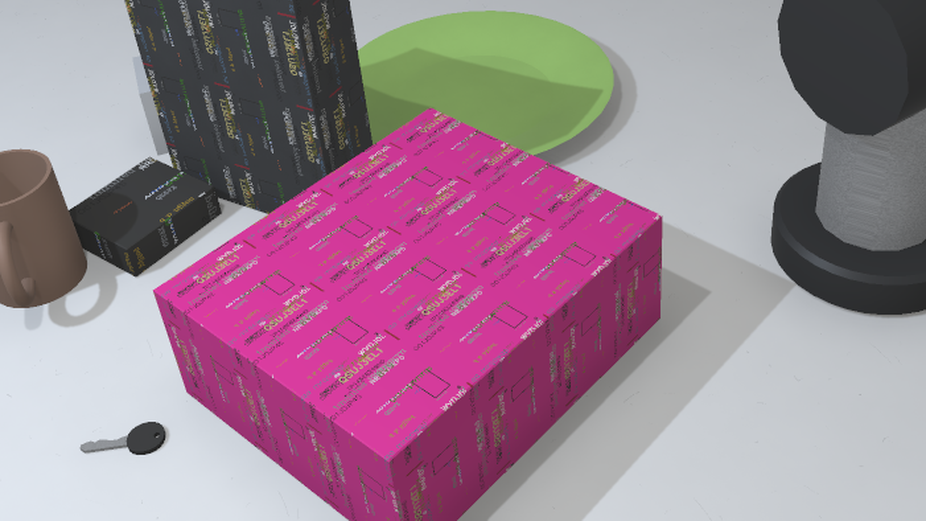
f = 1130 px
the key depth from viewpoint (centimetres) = 70.3
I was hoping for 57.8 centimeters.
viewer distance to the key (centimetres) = 70.3
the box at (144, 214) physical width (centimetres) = 9.2
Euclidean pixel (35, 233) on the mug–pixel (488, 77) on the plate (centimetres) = 40.4
